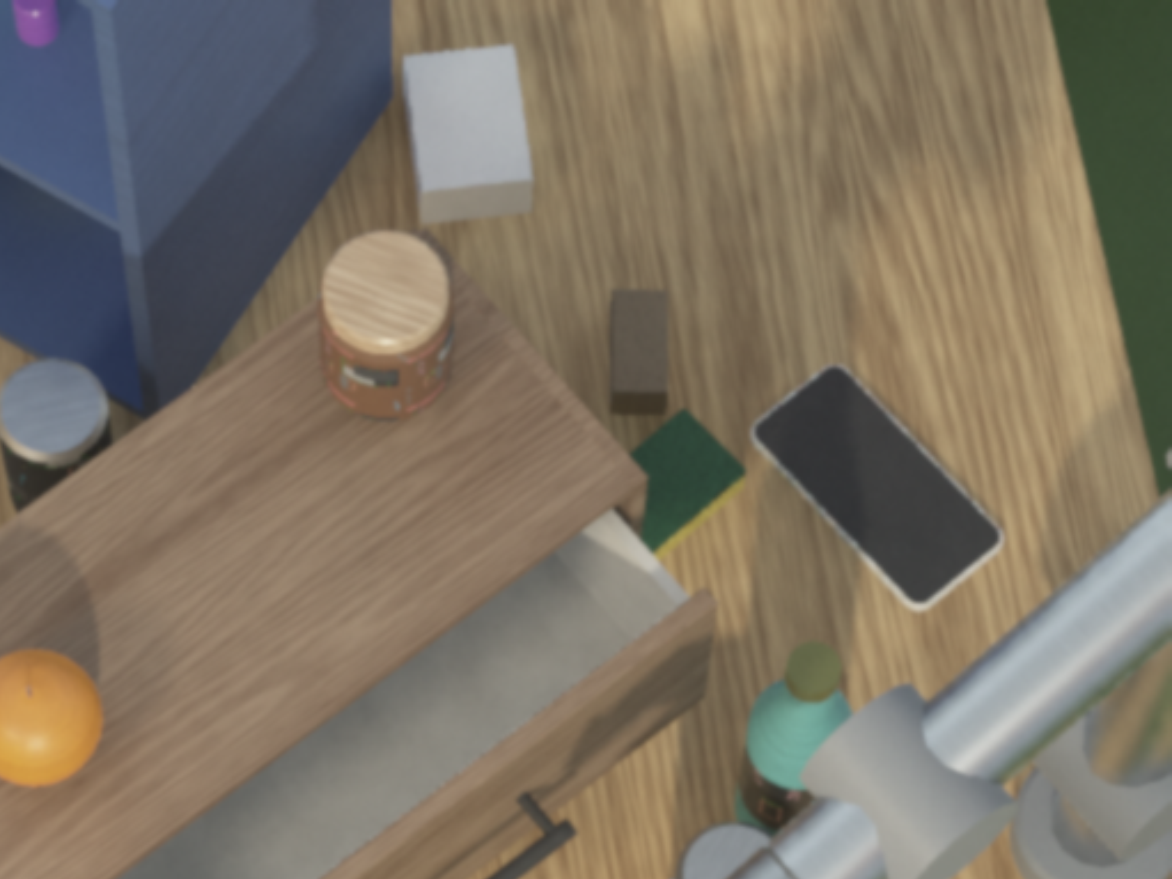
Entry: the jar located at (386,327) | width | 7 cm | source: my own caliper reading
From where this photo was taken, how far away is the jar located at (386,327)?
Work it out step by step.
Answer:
Physical size ≈ 7.0 cm (your figure)
Opposite edges: (319, 325), (452, 325)
Size in pixels = 452 − 319 = 133 px
Focal length ≈ 4960 px
Distance from the camera = focal length × physical size / size in pixels = 4960 × 7.0 / 133 = 261.1 cm
